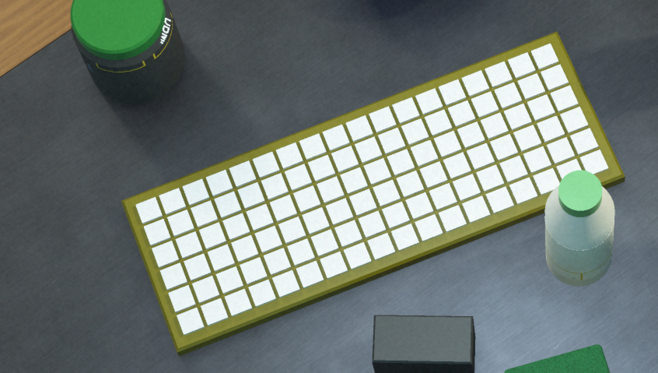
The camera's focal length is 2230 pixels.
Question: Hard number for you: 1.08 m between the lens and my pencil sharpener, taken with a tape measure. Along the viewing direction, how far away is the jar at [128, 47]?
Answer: About 1.65 m

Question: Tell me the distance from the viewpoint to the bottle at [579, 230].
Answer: About 1.56 m

